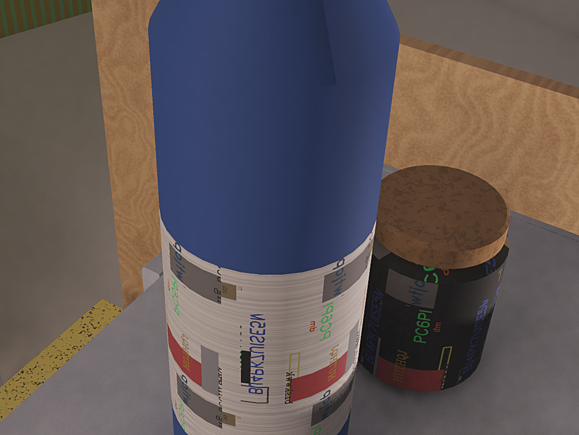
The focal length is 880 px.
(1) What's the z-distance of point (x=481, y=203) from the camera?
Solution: 44.3 cm
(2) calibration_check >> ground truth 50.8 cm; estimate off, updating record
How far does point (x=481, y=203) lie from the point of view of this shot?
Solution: 50.8 cm
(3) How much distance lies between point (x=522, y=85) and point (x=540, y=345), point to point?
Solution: 40.9 cm
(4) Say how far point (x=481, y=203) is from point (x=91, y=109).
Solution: 356.2 cm
